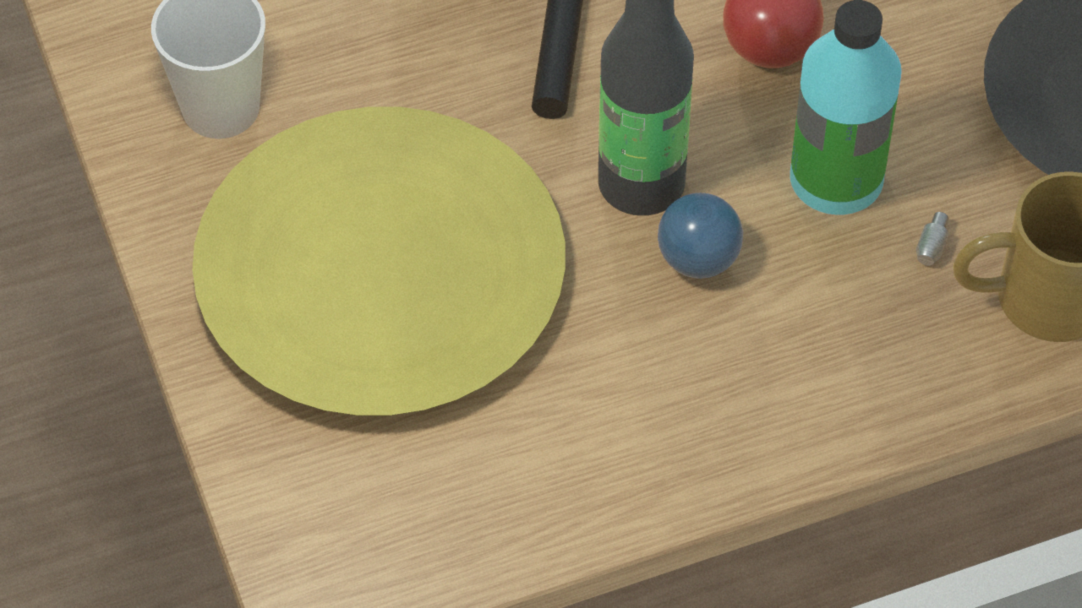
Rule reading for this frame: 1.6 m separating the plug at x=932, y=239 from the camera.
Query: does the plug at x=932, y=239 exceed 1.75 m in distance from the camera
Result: no
